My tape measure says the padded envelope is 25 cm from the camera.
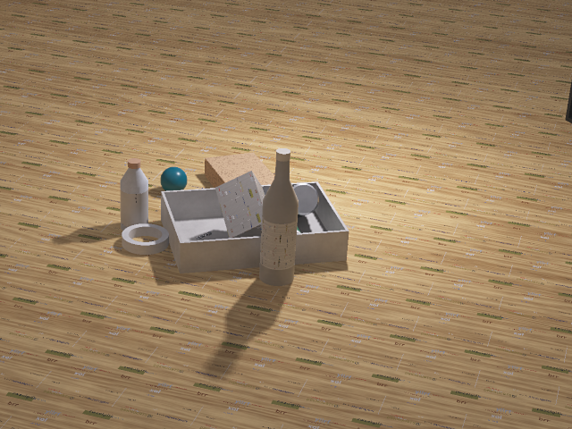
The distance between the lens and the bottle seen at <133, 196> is 280 cm.
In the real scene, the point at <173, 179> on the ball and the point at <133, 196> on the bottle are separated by 22 cm, point to point.
